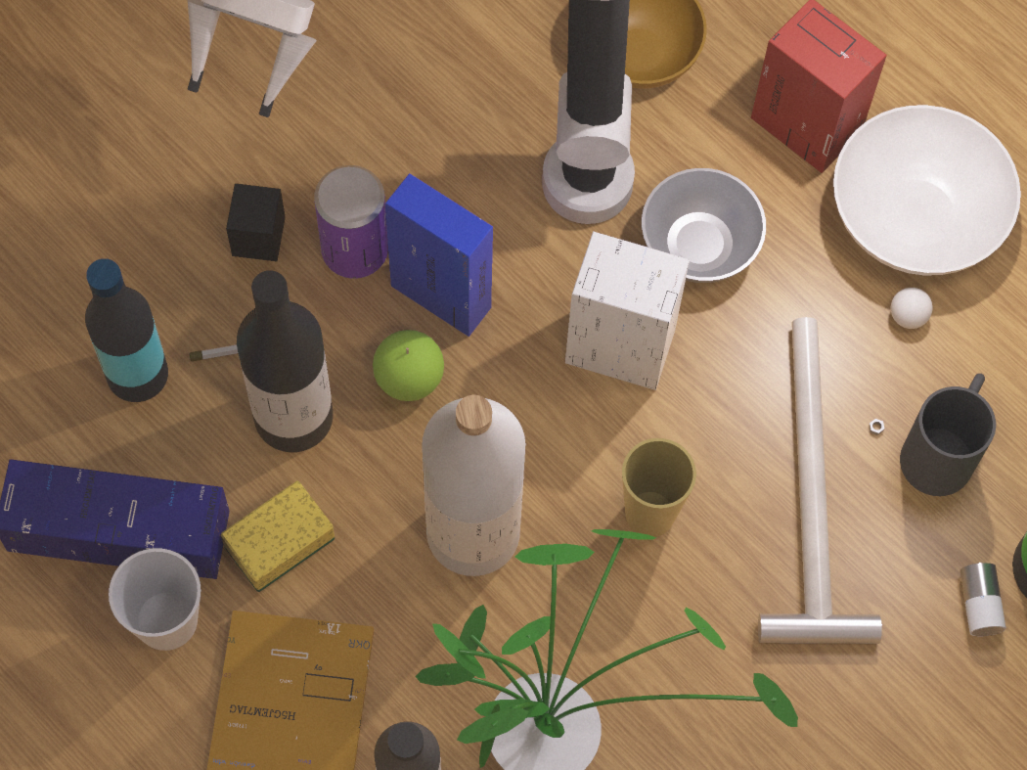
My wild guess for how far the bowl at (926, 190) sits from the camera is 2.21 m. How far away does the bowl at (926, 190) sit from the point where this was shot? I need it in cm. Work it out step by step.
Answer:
Physical size: about 17.8 cm
Opposite edges: (834, 190), (1019, 190)
Size in pixels = 1019 - 834 = 185 px
Focal length: about 2410 px
Distance = focal length * physical size / size in pixels = 2410 * 17.8 / 185 = 231.9 cm
